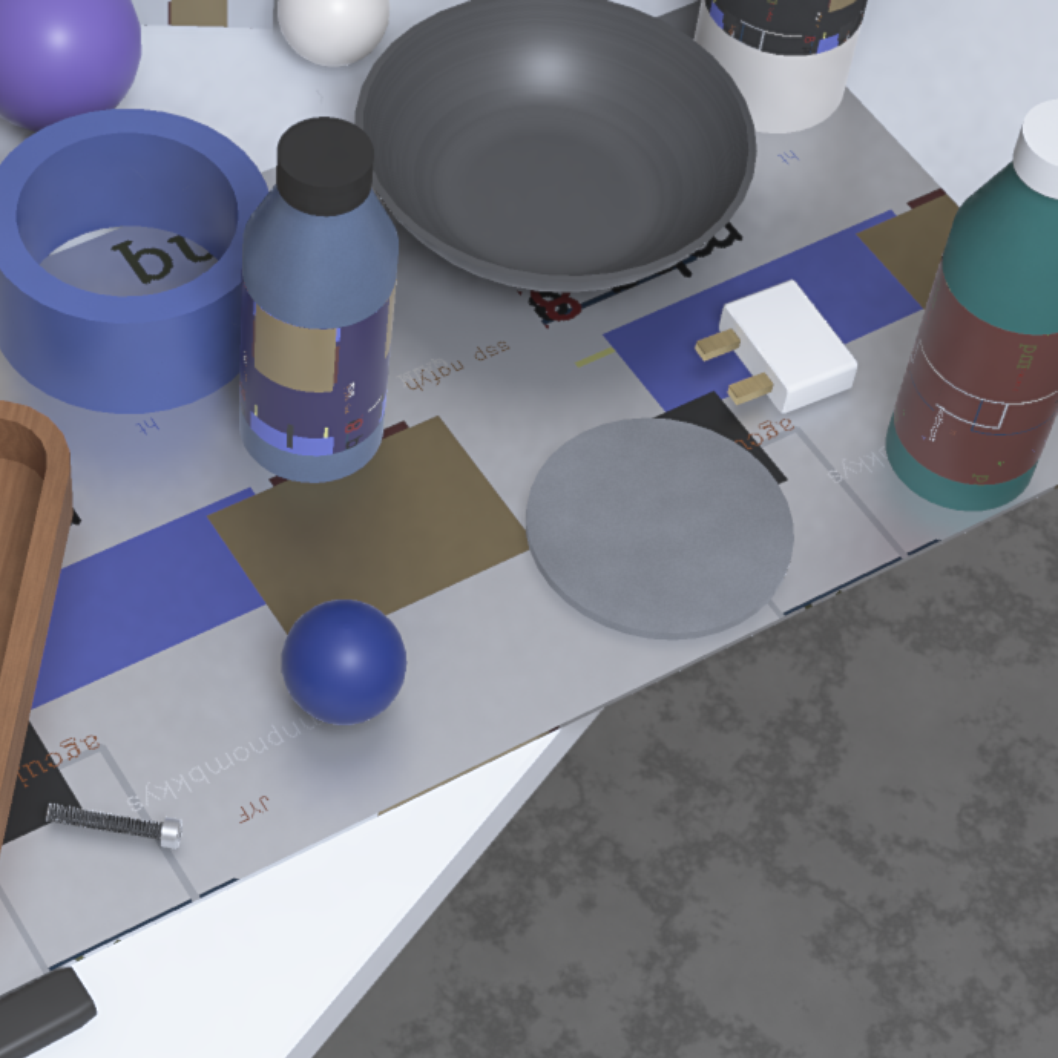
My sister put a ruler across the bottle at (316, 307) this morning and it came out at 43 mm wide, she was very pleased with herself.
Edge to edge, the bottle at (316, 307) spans 43 mm.
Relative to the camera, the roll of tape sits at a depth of 897 mm.
